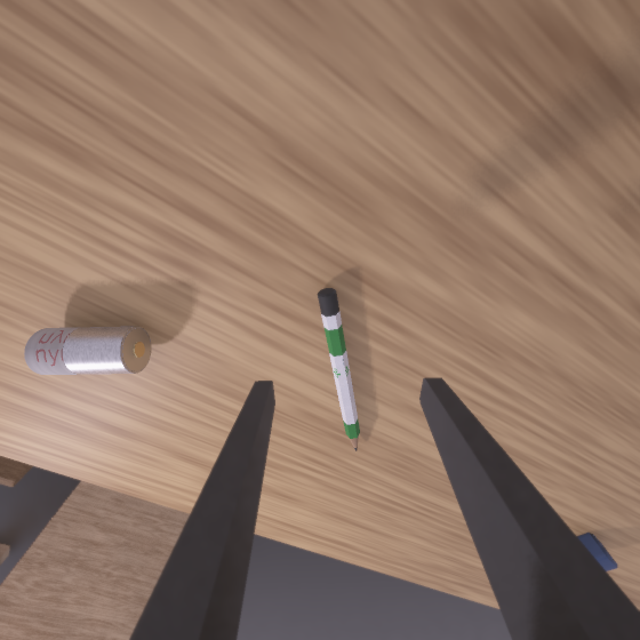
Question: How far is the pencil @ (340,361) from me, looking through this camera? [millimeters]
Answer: 163 millimeters

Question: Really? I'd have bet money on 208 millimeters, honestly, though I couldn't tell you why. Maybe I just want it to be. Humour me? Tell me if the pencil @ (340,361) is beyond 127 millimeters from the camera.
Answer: yes

